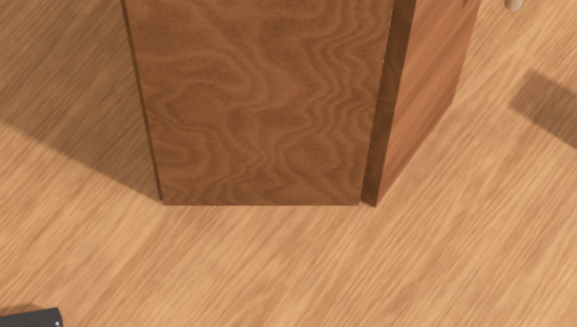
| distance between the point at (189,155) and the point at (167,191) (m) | 0.076 |
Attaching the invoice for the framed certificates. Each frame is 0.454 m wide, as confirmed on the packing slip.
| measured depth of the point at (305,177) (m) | 1.078 |
